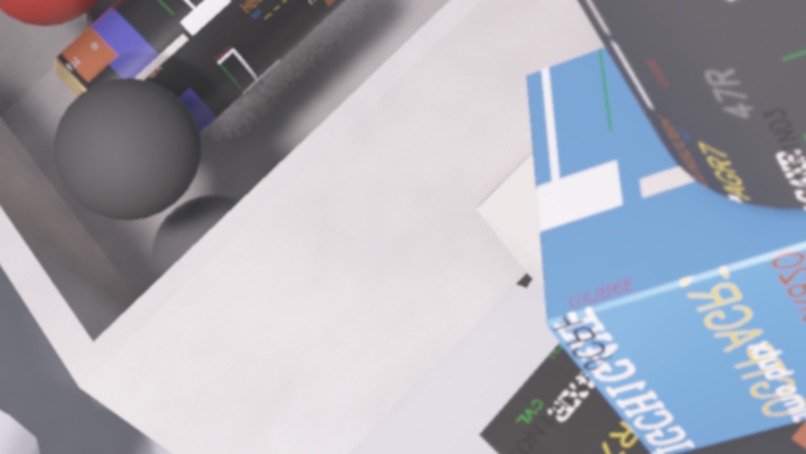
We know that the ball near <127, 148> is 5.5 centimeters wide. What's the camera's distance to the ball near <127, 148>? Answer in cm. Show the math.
Physical size ≈ 5.5 cm (given)
Edges: (76, 199), (178, 98)
Apparent size = √((178 − 76)² + (199 − 98)²) = 144 px
Focal length ≈ 1380 px
Depth = focal length × physical size ÷ apparent size = 1380 × 5.5 ÷ 144 = 52.7 cm
